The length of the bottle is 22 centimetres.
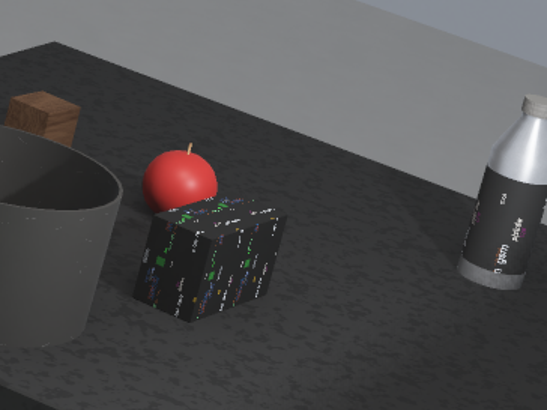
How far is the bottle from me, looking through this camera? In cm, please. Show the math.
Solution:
Physical size = 22.0 cm (from the question)
Endpoints: (486, 286), (542, 97)
Size in pixels = sqrt((542 - 486)**2 + (286 - 97)**2) = 197 px
Focal length ~ 3040 px
Depth = focal length * physical size / size in pixels = 3040 * 22.0 / 197 = 339.5 cm
